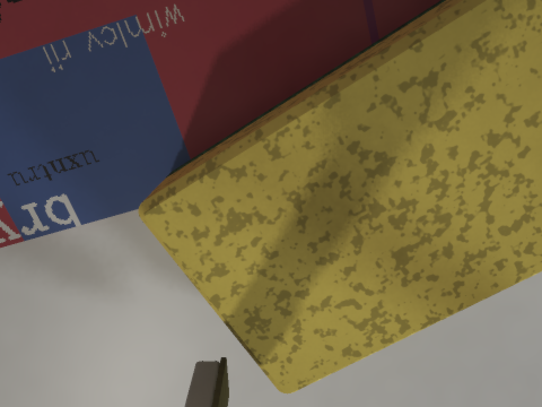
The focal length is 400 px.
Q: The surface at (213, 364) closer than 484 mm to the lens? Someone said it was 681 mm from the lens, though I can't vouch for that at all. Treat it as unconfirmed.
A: Yes.
